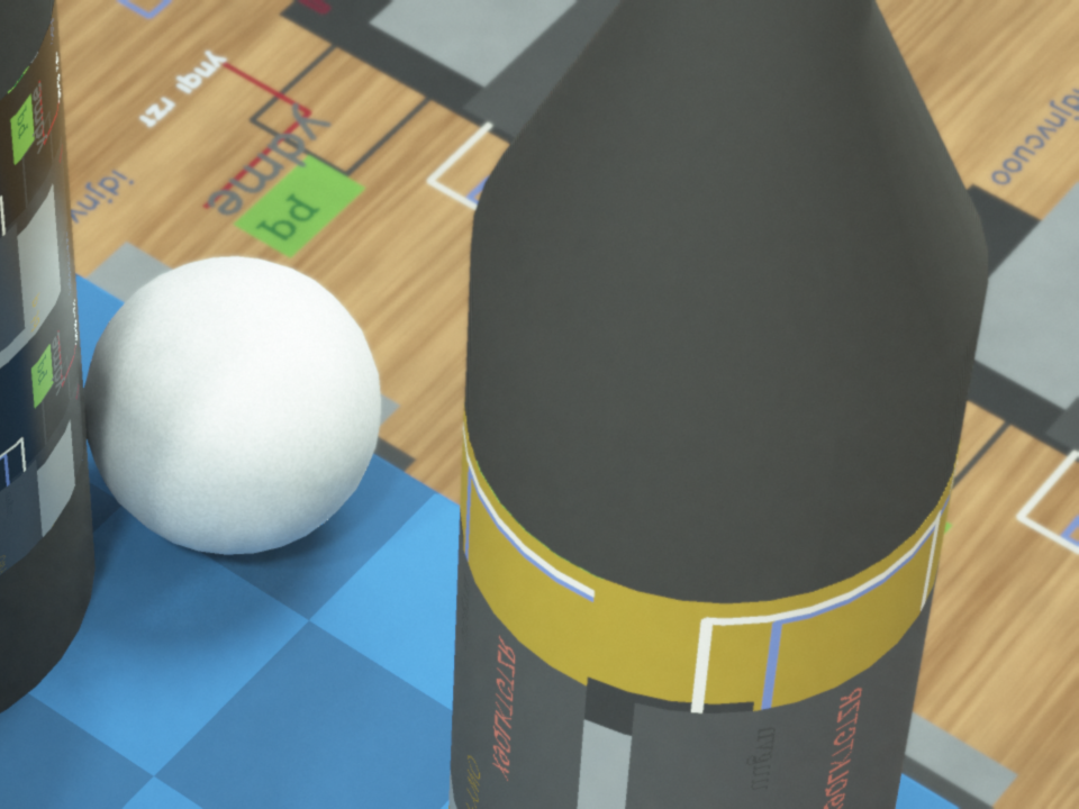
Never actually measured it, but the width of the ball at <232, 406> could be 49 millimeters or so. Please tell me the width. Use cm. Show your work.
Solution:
Depth: about 79.7 cm
Edges: (86, 415), (380, 395)
Span in the image = sqrt((380 - 86)^2 + (415 - 395)^2) = 295 px
Focal length: about 4240 px
True span = depth * span in the image / focal length = 79.7 * 295 / 4240 = 5.5 cm
